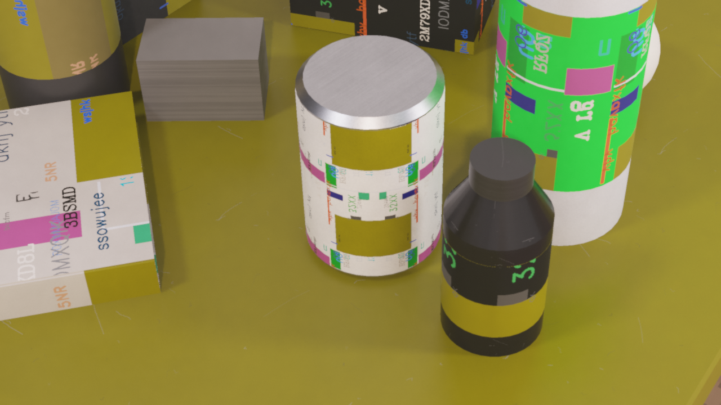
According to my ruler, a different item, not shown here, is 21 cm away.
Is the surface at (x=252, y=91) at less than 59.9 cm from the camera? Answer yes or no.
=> no
